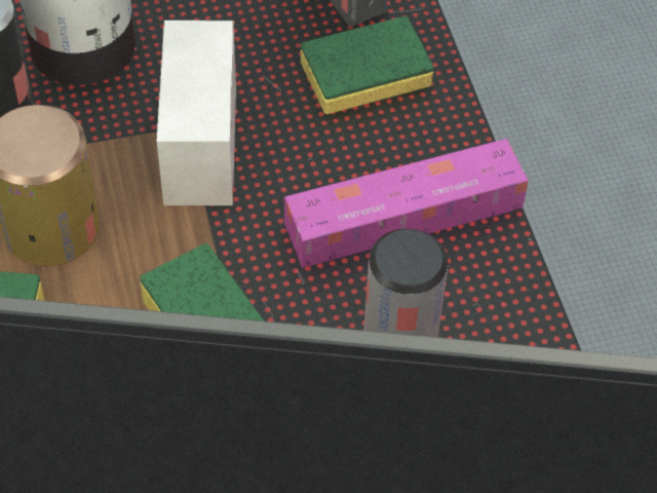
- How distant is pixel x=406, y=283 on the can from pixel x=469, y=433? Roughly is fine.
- Straight line: 36 cm.
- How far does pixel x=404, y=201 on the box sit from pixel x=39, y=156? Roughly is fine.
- Close to 28 cm.
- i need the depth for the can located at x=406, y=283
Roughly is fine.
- It's roughly 107 cm from the lens.
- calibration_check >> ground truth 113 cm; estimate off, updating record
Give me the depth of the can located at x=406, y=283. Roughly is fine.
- 113 cm from the camera.
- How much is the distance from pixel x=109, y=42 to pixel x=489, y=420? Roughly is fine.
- Straight line: 74 cm.
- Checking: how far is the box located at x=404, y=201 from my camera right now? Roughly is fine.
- Depth: 130 cm.
